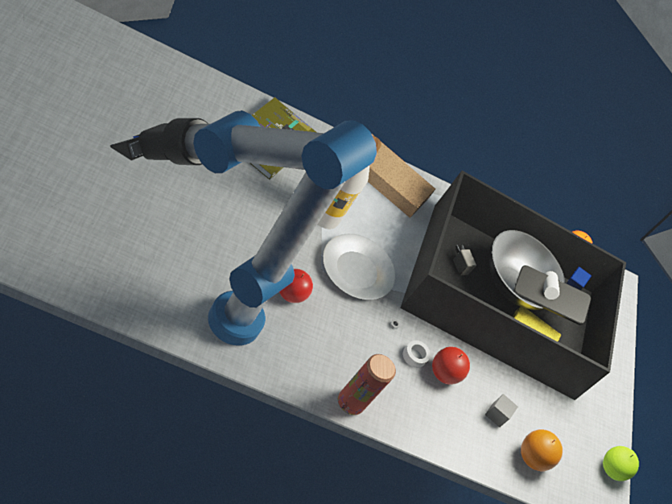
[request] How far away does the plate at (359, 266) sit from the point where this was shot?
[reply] 196 cm.
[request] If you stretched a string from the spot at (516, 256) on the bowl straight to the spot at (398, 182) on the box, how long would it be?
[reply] 29 cm.
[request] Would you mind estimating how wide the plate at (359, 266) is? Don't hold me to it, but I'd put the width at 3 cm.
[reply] 15 cm.
